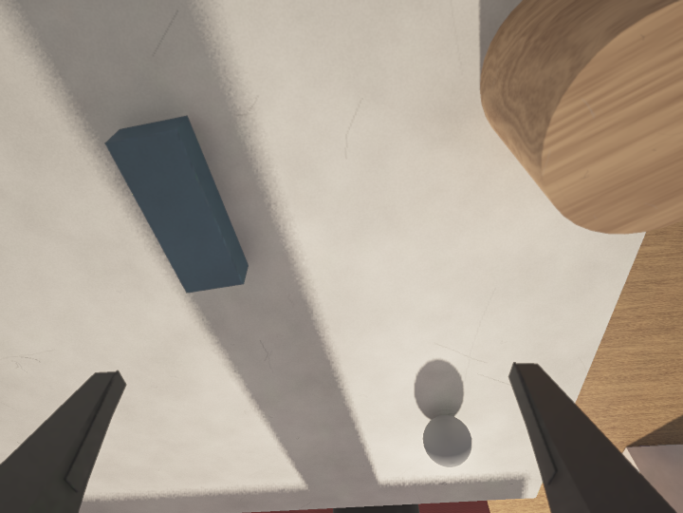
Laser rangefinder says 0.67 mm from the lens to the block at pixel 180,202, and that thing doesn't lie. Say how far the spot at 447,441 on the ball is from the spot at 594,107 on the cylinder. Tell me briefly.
Straight line: 213 mm.
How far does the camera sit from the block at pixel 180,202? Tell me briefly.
About 168 mm, going by the photo. Is 0.67 mm a typo?
